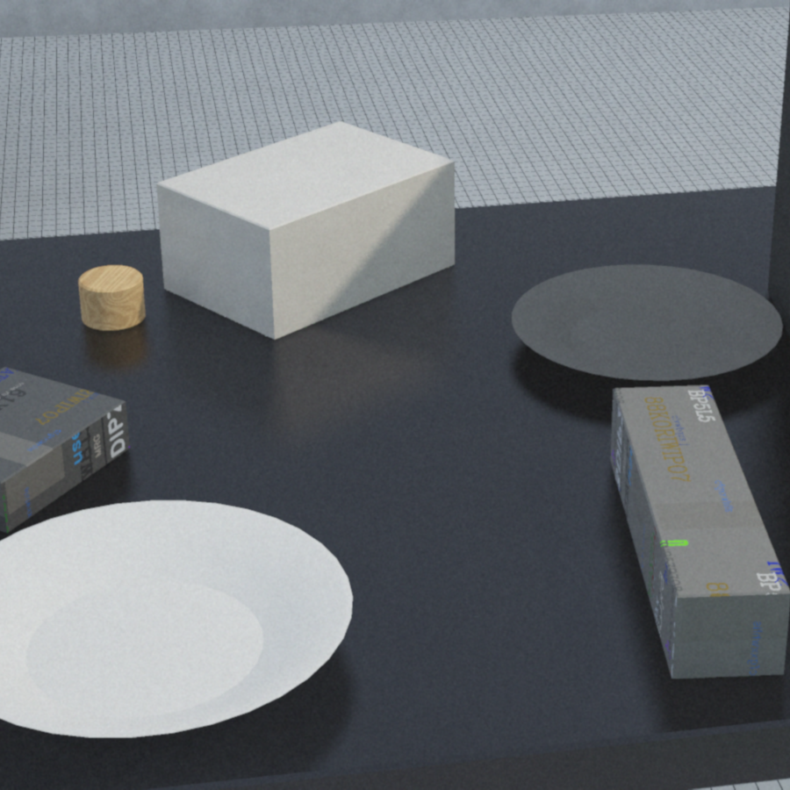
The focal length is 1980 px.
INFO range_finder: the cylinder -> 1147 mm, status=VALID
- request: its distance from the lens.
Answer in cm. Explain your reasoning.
Depth = 114.7 cm, as given
No estimate is needed, so the answer is 114.7 cm.
